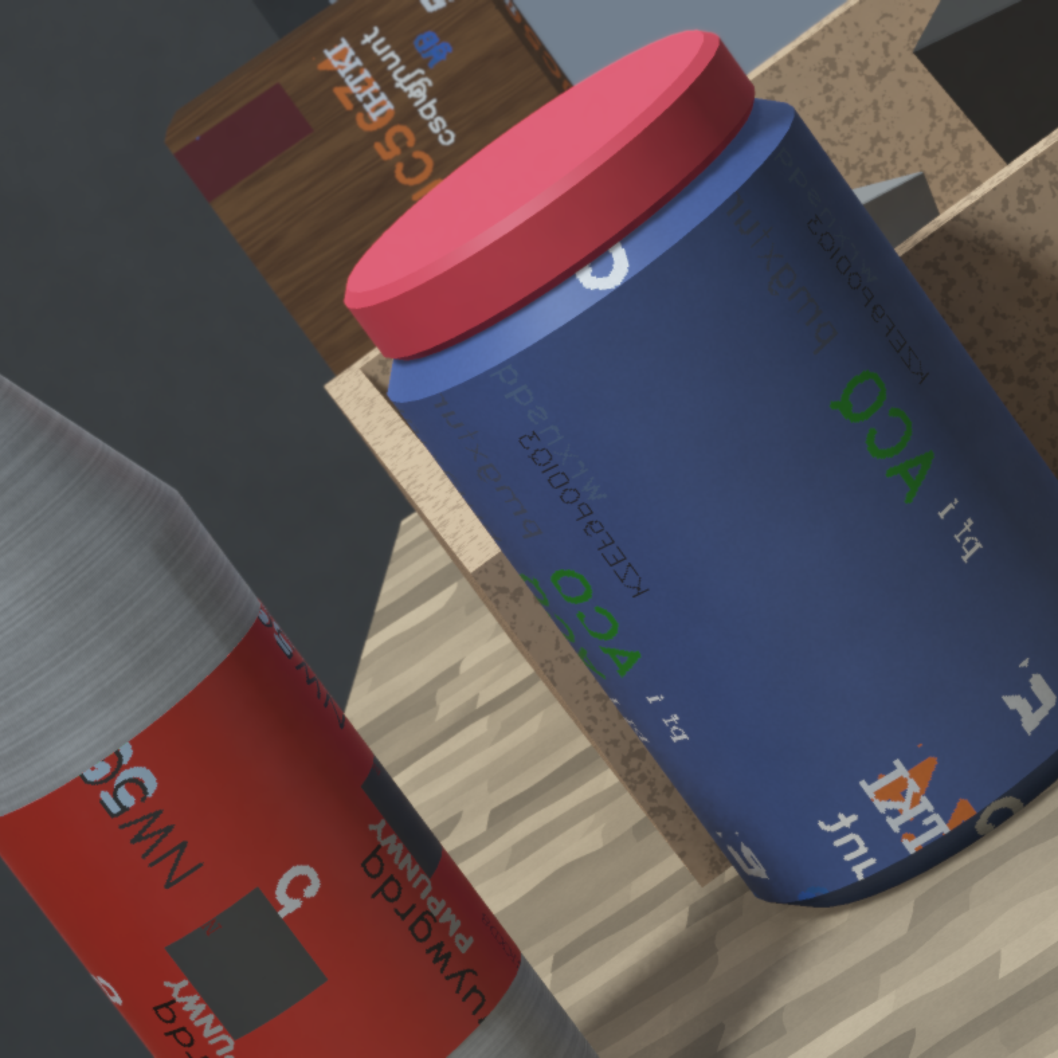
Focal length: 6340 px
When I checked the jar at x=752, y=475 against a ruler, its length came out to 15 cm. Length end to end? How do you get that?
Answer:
Real size = 15.0 cm (as stated)
There's nothing to calculate: the length is 15.0 cm.
